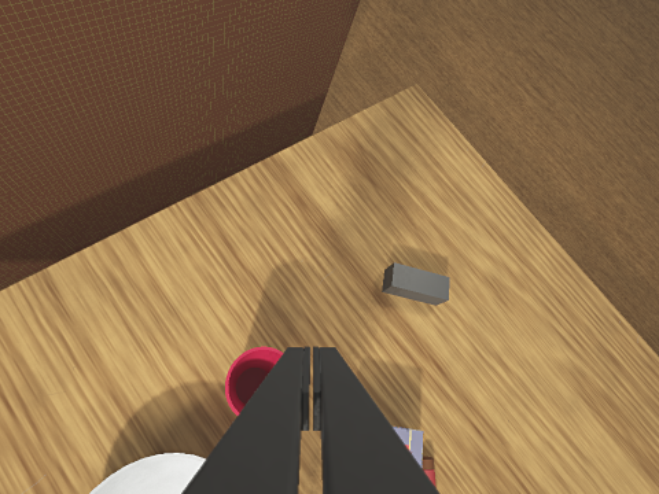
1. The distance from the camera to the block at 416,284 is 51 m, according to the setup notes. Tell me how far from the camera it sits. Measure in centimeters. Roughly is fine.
51 m can't be right. It looks like about 51 cm.
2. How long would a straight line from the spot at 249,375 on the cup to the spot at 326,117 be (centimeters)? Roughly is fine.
118 cm
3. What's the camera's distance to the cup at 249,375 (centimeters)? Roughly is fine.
44 cm
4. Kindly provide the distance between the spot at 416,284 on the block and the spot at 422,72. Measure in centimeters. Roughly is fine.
145 cm
